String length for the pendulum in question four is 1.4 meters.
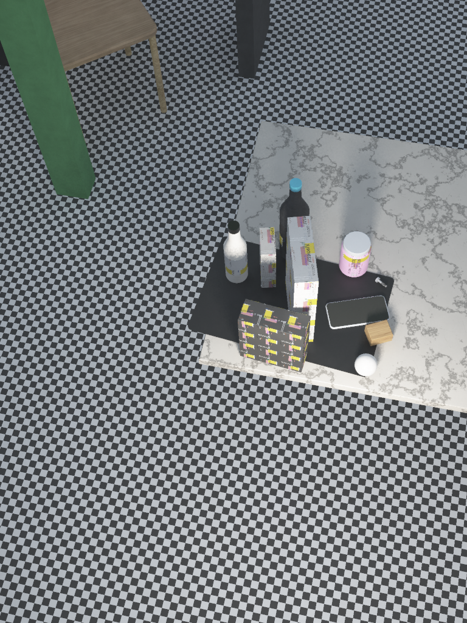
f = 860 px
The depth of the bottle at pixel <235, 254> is 2.2 meters.
